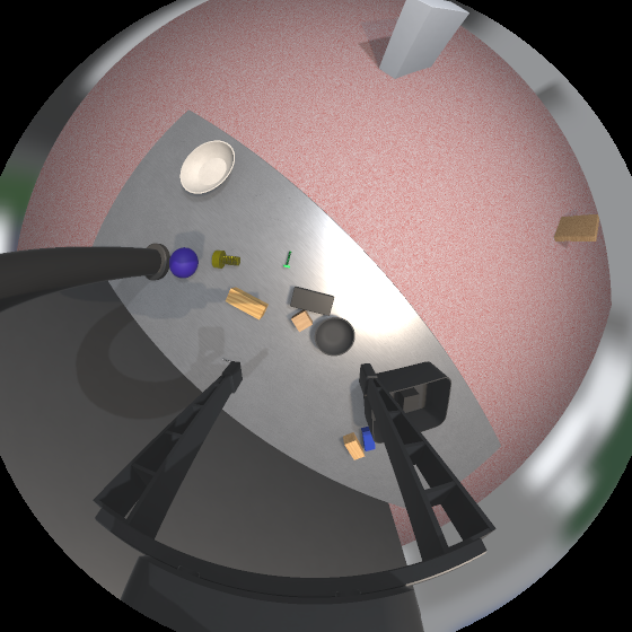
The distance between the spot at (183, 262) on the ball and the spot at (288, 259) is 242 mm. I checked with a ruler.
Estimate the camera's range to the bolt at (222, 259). That's 444 mm.
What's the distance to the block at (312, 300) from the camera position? It's 473 mm away.
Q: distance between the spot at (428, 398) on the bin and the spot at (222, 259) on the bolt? 689 mm
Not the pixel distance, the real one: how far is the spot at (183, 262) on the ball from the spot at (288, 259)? Straight line: 242 mm.
